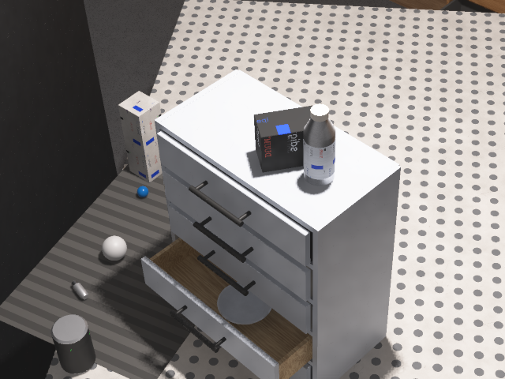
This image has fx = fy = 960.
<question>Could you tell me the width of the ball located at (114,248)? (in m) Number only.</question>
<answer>0.05</answer>
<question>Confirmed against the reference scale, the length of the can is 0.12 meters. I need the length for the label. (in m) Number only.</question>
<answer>0.12</answer>
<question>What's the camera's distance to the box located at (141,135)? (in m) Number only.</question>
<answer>2.19</answer>
